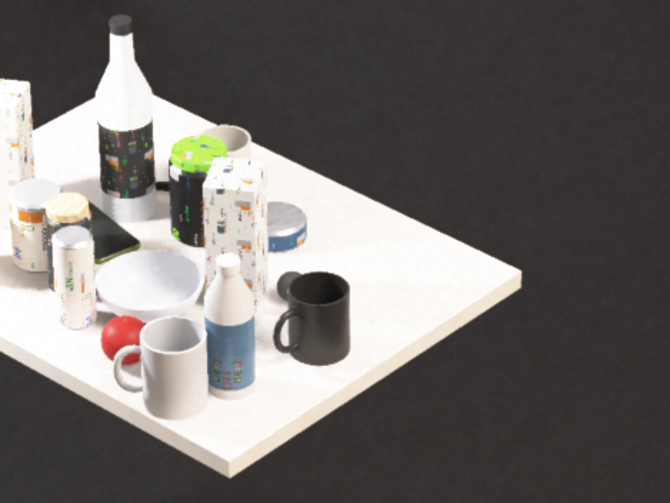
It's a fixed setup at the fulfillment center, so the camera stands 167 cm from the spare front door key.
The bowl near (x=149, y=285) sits 477 cm from the camera.
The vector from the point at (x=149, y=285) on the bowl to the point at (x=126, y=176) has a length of 18 cm.
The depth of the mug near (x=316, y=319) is 459 cm.
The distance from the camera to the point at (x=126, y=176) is 487 cm.
